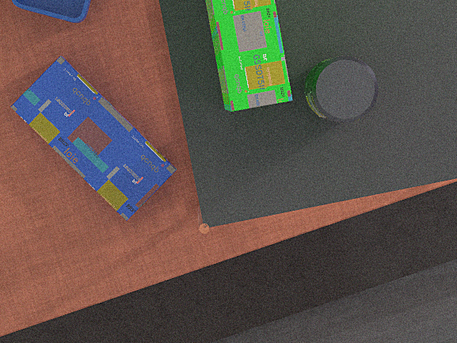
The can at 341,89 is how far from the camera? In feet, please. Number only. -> 6.1
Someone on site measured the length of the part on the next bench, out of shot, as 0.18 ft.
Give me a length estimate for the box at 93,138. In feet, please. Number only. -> 0.6
